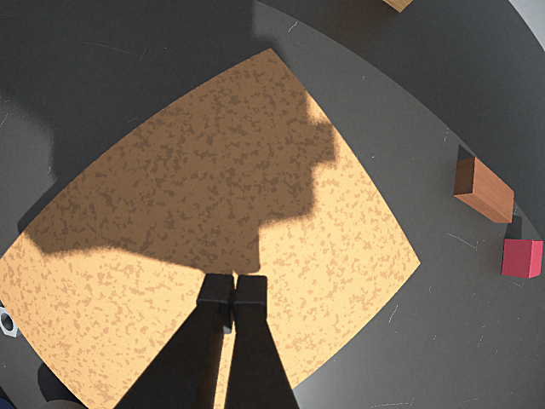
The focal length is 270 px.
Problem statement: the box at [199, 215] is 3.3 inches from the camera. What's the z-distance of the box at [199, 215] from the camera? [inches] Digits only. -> 3.3
